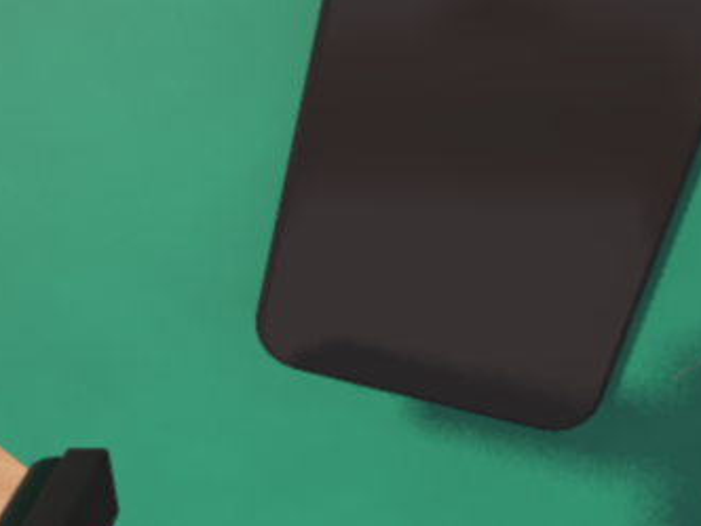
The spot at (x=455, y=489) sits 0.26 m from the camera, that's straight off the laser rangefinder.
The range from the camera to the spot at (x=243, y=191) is 0.234 m.
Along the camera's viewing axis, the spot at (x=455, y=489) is 0.26 m out.
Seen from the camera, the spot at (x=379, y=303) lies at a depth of 0.23 m.
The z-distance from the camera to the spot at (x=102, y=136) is 0.233 m.
